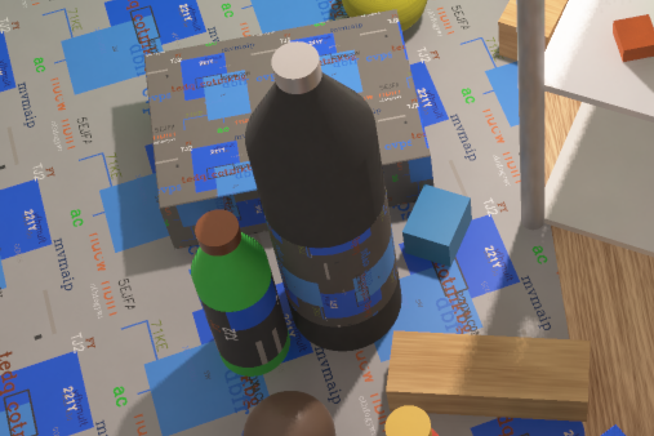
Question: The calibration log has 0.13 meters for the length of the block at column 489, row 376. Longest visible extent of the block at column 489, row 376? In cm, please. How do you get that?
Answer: True size ≈ 13.0 cm (your figure)
So the length is 13.0 cm.
